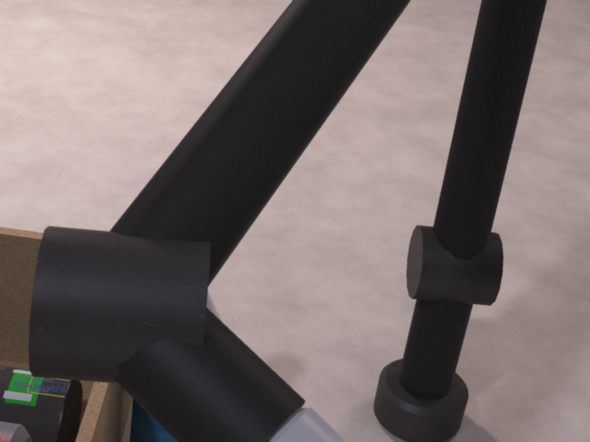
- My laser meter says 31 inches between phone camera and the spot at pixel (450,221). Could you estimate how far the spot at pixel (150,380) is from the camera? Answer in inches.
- approximately 15.1 inches
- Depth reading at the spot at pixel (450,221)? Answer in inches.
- 31 inches
